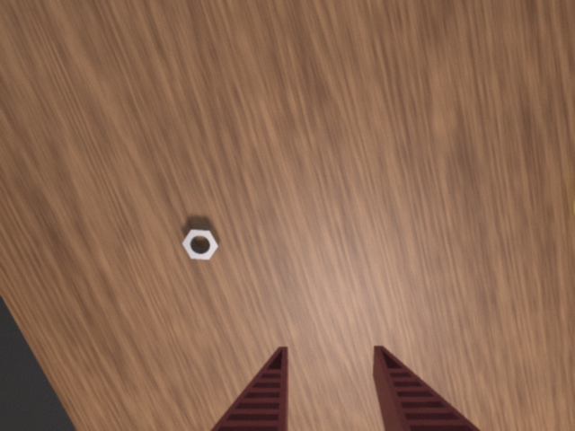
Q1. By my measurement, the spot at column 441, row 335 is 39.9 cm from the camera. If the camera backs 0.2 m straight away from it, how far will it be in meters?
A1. 0.599 m

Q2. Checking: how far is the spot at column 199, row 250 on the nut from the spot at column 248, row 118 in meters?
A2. 0.118 m

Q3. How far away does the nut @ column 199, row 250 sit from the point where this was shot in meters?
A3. 0.368 m

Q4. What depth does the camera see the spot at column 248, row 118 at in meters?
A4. 0.34 m

